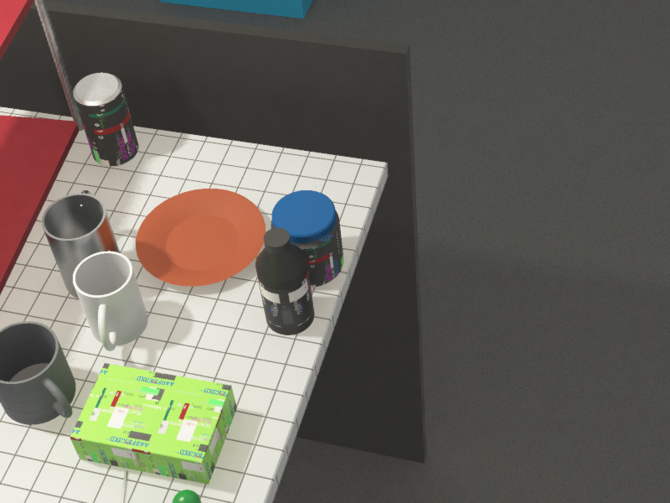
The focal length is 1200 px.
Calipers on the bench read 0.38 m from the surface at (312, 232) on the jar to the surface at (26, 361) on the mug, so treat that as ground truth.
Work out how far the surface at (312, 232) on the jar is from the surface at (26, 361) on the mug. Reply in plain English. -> The vector from the surface at (312, 232) on the jar to the surface at (26, 361) on the mug has a length of 0.38 m.
